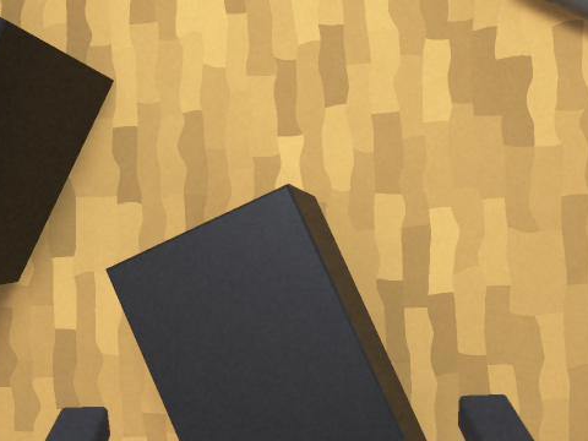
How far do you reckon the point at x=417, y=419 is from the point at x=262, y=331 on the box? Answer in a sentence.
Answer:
The point at x=262, y=331 on the box and the point at x=417, y=419 are 4.4 inches apart.
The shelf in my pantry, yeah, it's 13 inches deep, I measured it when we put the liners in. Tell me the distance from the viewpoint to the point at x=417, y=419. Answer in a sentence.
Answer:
The point at x=417, y=419 has a depth from the camera of 10.5 inches.
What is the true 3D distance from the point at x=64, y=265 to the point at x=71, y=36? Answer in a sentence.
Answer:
From the point at x=64, y=265 to the point at x=71, y=36 it is 3.9 inches.
